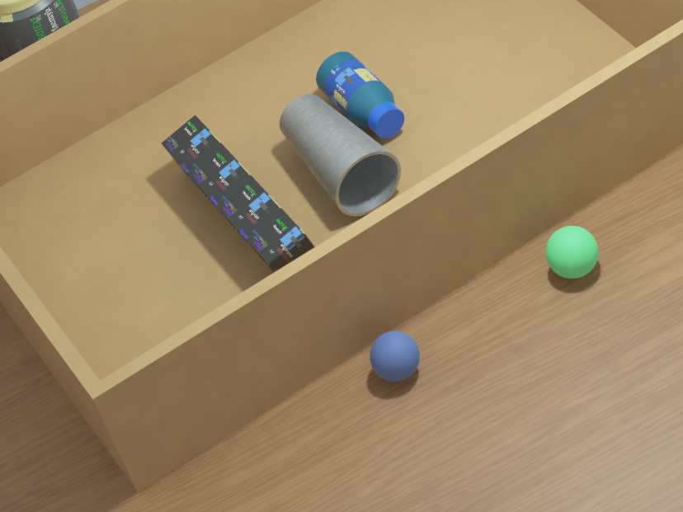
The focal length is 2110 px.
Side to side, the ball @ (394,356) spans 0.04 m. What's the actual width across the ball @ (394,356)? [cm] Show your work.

Actual size = 4.0 cm (given)
No estimate is needed, so the answer is 4.0 cm.
